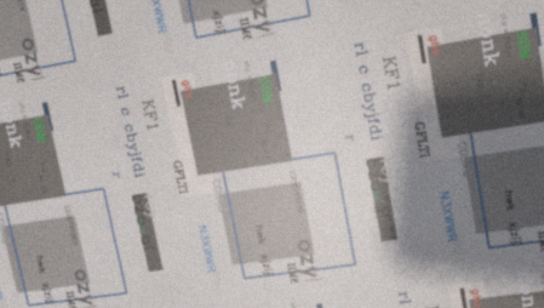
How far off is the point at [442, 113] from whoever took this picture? about 18.4 cm
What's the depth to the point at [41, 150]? about 20.9 cm
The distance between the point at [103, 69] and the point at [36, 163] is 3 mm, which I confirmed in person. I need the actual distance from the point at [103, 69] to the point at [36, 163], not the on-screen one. That 3 mm doesn't fit this picture. I'd estimate 3 cm.
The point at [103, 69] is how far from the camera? about 20.2 cm
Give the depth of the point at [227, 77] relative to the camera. about 19.5 cm
